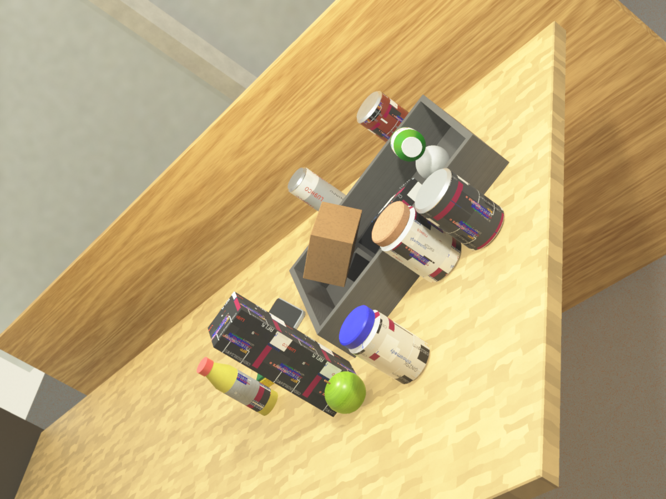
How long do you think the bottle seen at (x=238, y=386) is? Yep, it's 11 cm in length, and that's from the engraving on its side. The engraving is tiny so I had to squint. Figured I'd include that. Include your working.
True size ~ 11.0 cm (your figure)
So the length is 11.0 cm.
